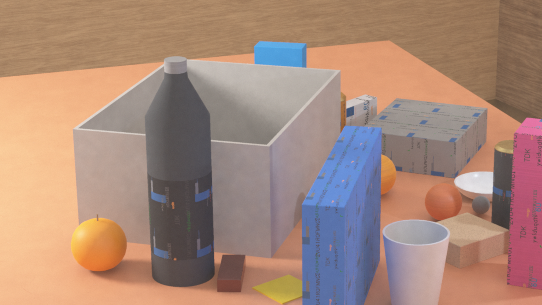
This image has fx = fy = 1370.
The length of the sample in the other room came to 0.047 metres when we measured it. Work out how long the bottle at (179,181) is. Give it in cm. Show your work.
Depth ≈ 184.3 cm
Endpoints: (175, 56), (182, 286)
Size in the image = √((182 − 175)² + (286 − 56)²) = 230 px
Physical size = depth × size in the image ÷ focal length = 184.3 × 230 ÷ 1370 = 30.9 cm
